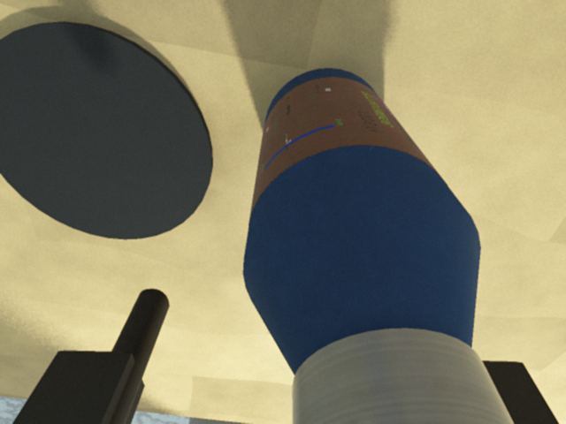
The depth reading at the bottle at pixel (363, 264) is 5.4 centimeters.
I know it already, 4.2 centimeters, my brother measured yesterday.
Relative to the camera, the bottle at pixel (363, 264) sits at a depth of 4.2 centimeters.
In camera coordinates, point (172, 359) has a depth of 19 centimeters.
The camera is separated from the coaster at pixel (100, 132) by 11.3 centimeters.
